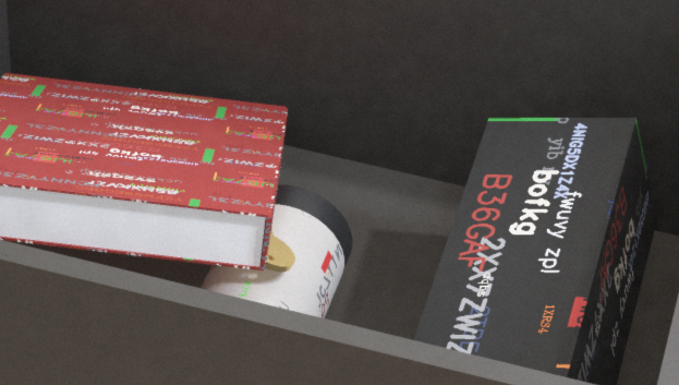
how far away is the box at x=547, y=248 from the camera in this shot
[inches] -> 37.8 in
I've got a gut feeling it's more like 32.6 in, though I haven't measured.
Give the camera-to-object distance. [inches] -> 37.8 in
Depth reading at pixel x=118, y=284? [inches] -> 32.2 in
